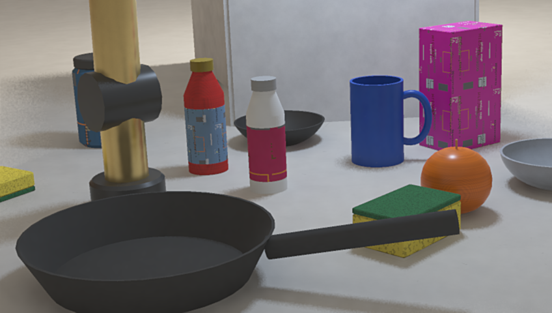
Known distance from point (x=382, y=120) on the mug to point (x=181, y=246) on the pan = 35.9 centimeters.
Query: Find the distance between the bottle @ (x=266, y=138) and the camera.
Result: ~107.9 centimeters
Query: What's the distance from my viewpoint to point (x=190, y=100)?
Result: ~116.4 centimeters
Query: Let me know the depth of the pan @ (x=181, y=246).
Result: ~92.9 centimeters
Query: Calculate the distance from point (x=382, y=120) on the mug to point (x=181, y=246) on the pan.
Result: 35.9 centimeters
